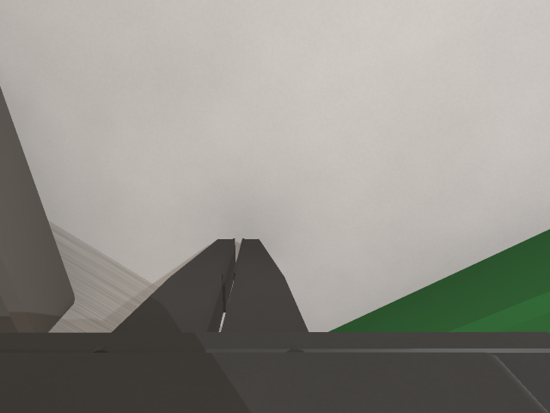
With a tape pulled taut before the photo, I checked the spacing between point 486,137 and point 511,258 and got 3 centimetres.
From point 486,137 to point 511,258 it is 3 centimetres.
